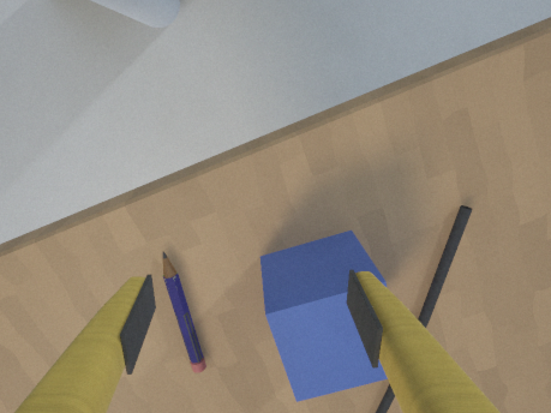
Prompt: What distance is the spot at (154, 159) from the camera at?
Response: 0.82m

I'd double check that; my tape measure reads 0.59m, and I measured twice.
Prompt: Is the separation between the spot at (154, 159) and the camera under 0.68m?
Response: yes

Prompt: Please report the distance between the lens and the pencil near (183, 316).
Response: 0.16m

